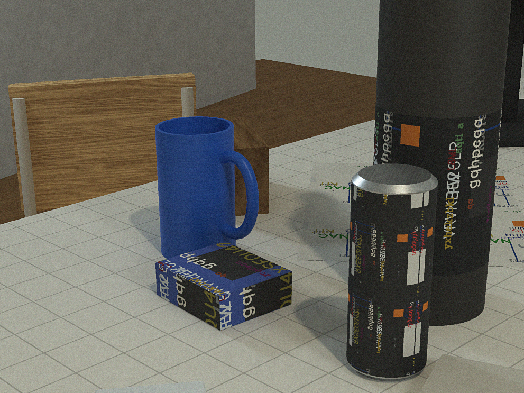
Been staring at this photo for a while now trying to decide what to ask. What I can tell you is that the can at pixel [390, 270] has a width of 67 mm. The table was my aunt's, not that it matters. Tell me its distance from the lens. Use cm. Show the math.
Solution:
Actual size = 6.7 cm (your figure)
Edges: (349, 271), (431, 273)
Size in the image = √((431 − 349)² + (273 − 271)²) = 82 px
Focal length ≈ 910 px
Distance = focal length × actual size ÷ size in the image = 910 × 6.7 ÷ 82 = 74.4 cm
